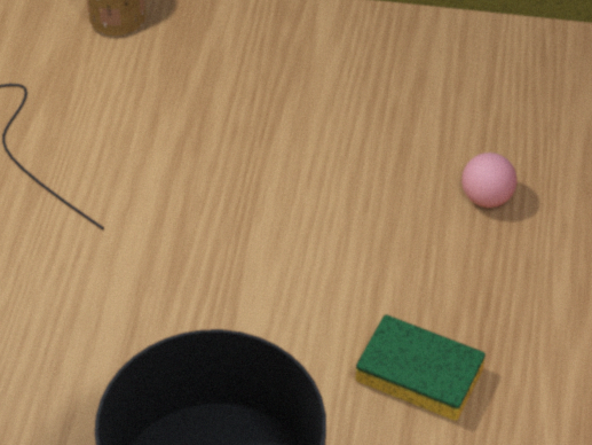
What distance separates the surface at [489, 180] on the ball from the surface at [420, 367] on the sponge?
I'd say 0.23m.

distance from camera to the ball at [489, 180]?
The ball at [489, 180] sits about 1.68m away.

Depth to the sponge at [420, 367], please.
It's 1.56m away.

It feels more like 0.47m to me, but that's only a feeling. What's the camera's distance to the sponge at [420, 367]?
The depth is 1.56m.

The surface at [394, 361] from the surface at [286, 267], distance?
I'd say 0.17m.

